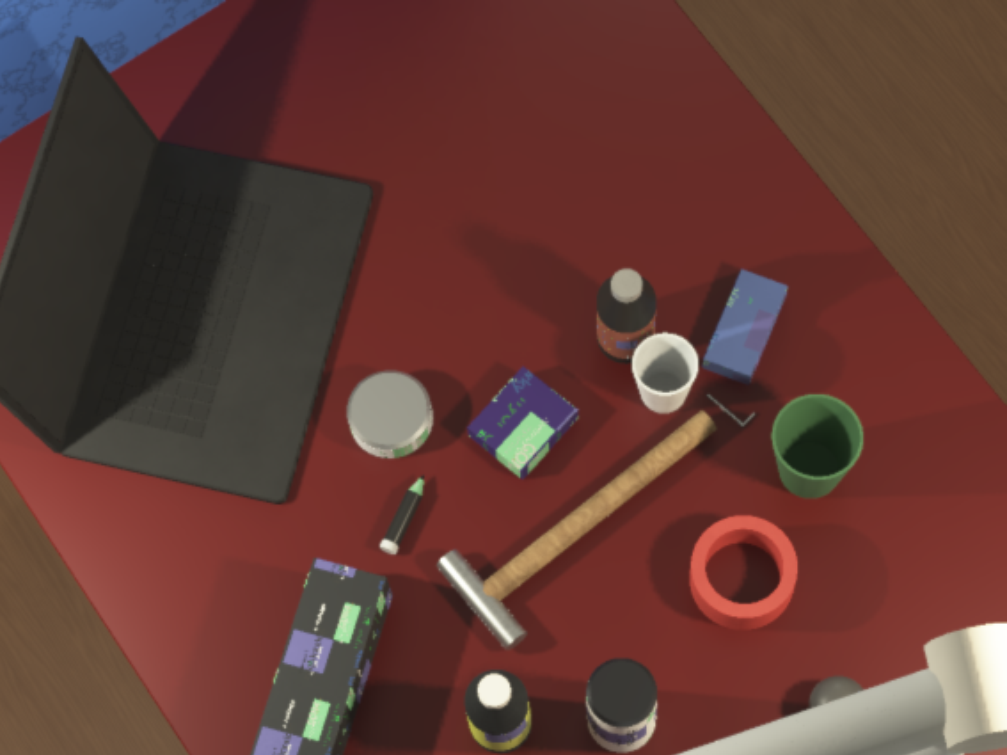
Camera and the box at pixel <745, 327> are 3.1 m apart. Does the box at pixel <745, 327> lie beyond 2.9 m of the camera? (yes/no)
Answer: Yes.
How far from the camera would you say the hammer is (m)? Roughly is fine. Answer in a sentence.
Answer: Along the camera's viewing axis, the hammer is 3 m out.
